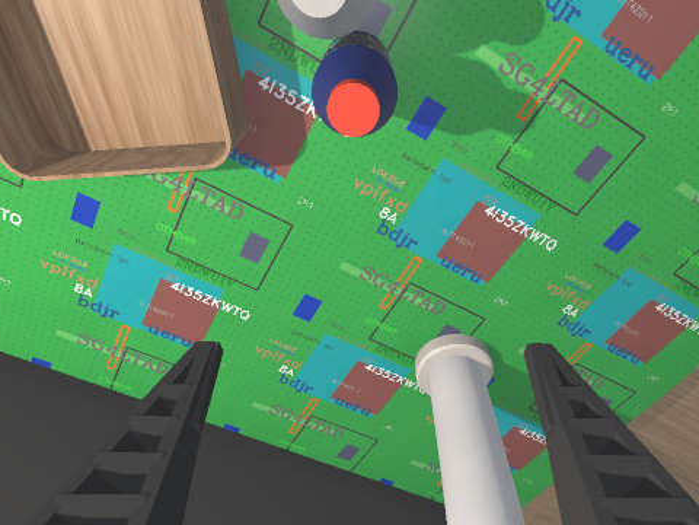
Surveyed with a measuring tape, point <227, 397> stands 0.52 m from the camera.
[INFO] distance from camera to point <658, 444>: 1.538 m
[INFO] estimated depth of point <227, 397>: 0.52 m
